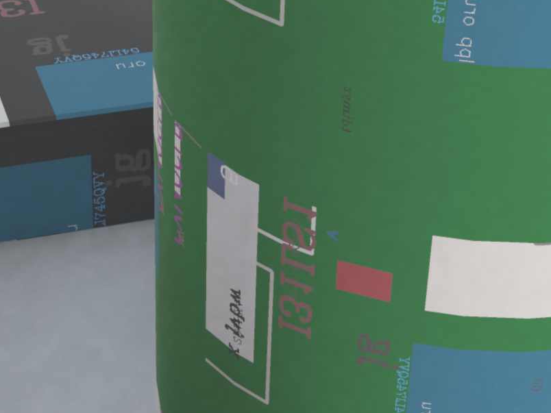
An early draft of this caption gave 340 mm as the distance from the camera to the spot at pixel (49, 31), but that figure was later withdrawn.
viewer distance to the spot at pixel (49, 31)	379 mm
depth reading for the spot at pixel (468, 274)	189 mm
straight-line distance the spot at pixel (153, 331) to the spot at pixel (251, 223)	140 mm
